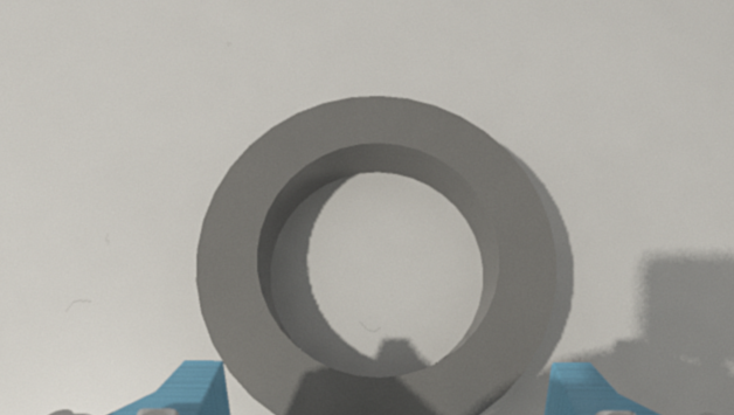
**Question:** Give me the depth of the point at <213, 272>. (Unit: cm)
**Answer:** 16

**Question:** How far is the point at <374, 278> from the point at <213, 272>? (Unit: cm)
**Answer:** 6

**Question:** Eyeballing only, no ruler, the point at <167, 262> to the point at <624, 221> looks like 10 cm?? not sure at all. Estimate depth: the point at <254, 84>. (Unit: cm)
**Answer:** 21

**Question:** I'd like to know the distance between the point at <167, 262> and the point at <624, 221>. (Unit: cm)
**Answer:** 17

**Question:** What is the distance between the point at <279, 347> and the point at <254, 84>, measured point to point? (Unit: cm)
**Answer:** 11

